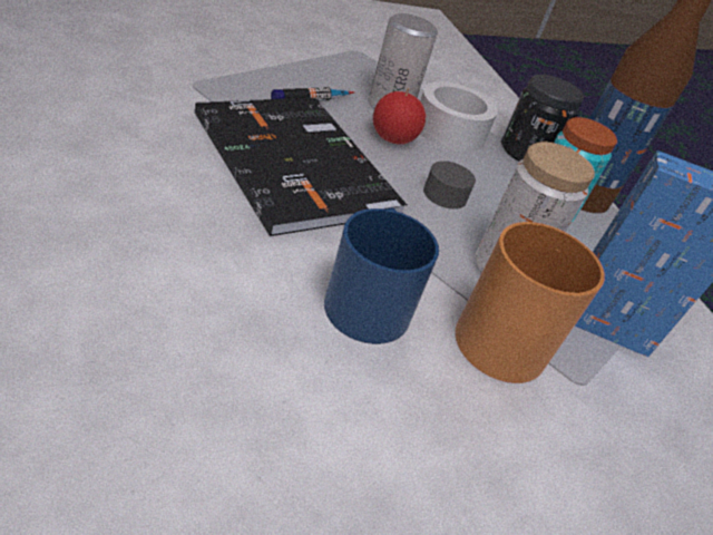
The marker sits 80.2 cm from the camera.
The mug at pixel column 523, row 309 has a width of 8.2 cm.
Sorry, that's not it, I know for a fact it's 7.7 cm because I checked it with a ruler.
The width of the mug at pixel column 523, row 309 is 7.7 cm.
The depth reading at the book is 62.9 cm.
